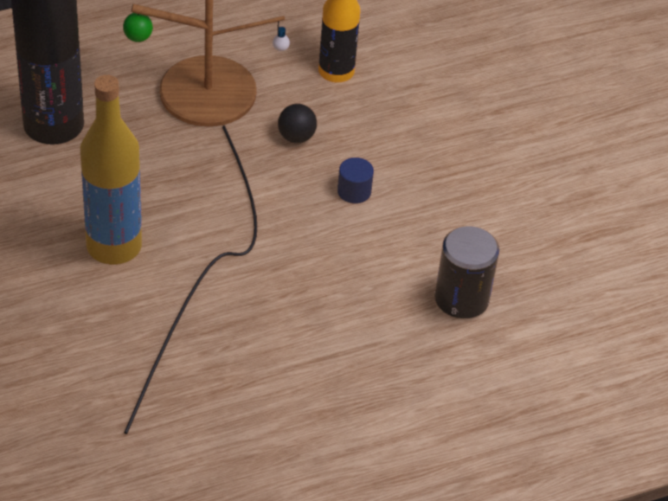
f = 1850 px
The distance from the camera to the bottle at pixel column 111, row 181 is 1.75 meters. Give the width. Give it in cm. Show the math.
Depth: about 175.0 cm, as given
Edges: (81, 170), (139, 168)
Span in pixels = sqrt((139 - 81)^2 + (170 - 168)^2) = 58 px
Real span = depth * span in pixels / focal length = 175.0 * 58 / 1850 = 5.5 cm
